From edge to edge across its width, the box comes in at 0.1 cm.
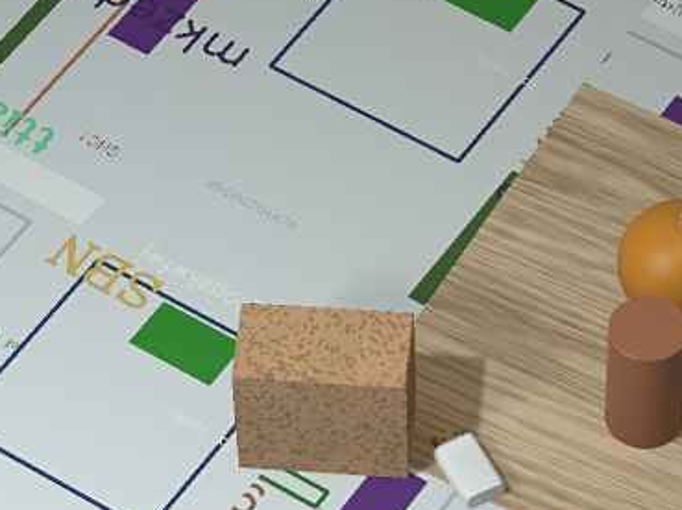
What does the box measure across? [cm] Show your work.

0.1 cm can't be right, so I'll go by the picture.
Depth ~ 232.5 cm
Edge pixels: (233, 384), (415, 396)
Size in the image = sqrt((415 - 233)**2 + (396 - 384)**2) = 182 px
Focal length ~ 4280 px
Physical size = depth * size in the image / focal length = 232.5 * 182 / 4280 = 9.9 cm
